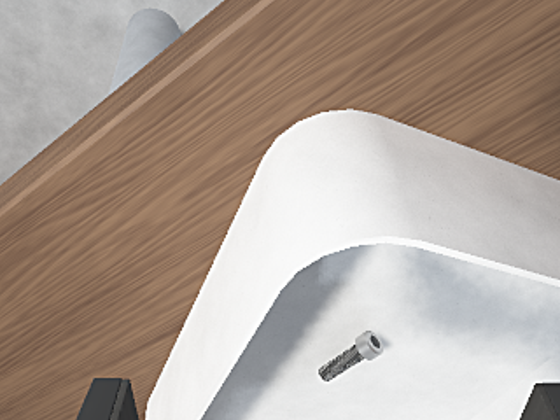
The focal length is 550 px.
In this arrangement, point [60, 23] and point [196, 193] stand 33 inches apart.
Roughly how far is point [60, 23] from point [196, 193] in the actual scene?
33 inches
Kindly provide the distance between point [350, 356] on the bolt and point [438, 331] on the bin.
2.1 inches
